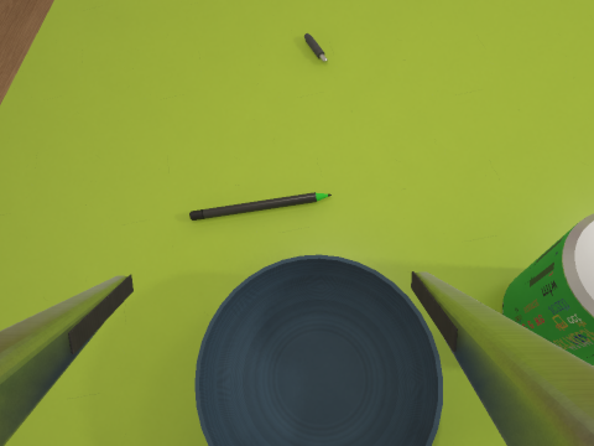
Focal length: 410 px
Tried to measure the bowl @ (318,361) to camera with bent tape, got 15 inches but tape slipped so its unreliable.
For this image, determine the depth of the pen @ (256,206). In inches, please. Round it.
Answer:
15 inches
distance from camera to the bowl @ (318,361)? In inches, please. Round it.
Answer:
12 inches
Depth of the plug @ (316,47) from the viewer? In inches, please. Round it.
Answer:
18 inches
